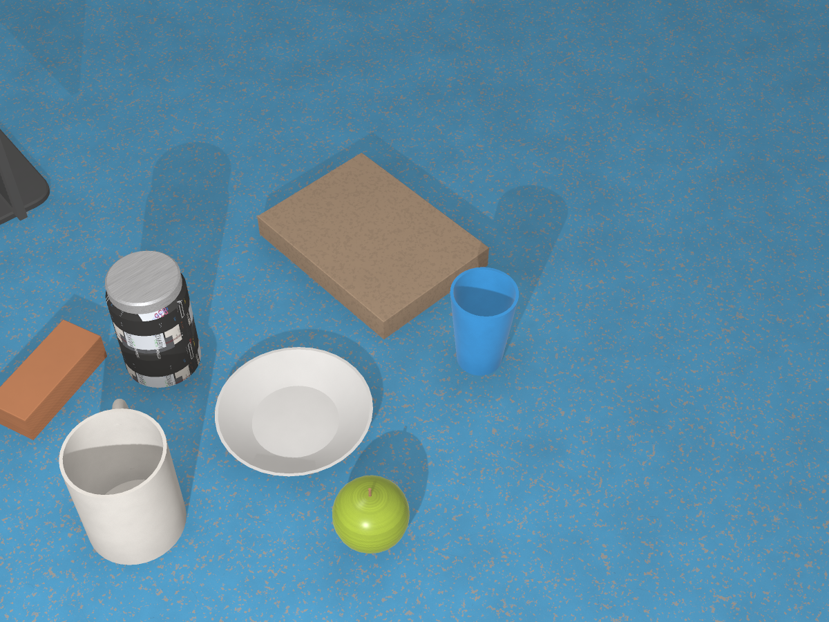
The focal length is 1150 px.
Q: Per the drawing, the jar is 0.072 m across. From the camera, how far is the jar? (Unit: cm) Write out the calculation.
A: Actual span = 7.2 cm (from the question)
Opposite edges: (115, 328), (191, 309)
Span in pixels = √((191 − 115)² + (328 − 309)²) = 78 px
Distance = focal length × actual span / span in pixels = 1150 × 7.2 / 78 = 106.2 cm
